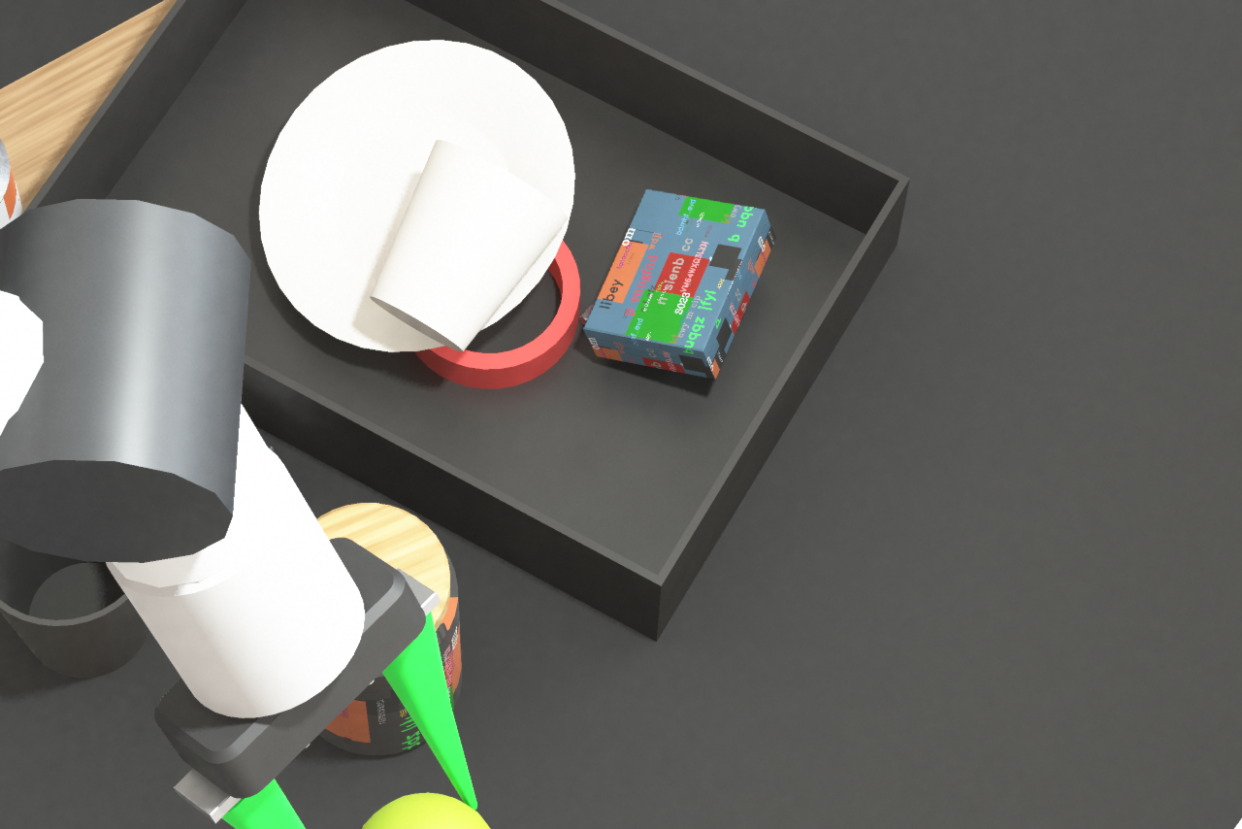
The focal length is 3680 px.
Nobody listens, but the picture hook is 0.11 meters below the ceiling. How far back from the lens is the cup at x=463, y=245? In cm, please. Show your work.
Actual size ≈ 6.5 cm
Edge pixels: (404, 215), (516, 283)
Size in pixels = sqrt((516 - 404)^2 + (283 - 215)^2) = 131 px
Depth = focal length * actual size / size in pixels = 3680 * 6.5 / 131 = 182.6 cm
